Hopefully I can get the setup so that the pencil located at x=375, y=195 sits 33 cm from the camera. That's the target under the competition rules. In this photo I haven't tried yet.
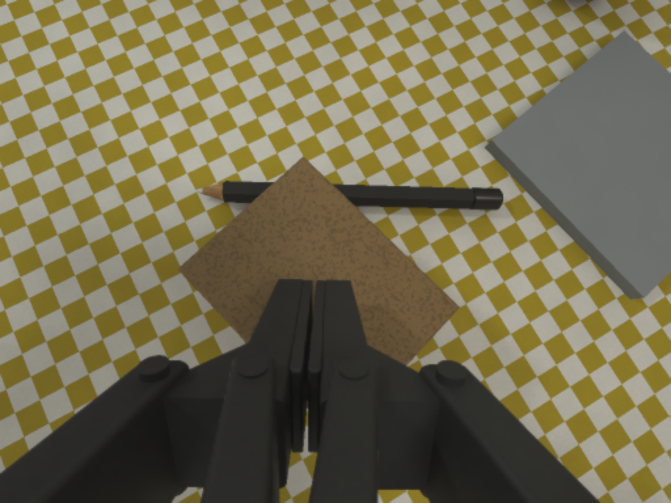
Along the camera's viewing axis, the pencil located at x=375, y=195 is 15.7 cm out.
